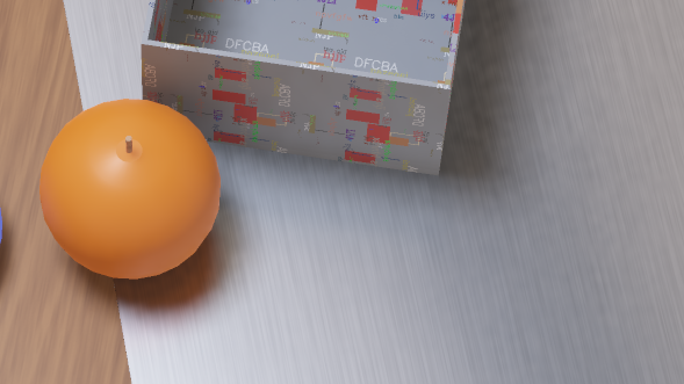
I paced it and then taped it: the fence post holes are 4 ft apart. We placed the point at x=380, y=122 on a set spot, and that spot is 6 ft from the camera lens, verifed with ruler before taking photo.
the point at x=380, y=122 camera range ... 6 ft
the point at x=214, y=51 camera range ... 6 ft
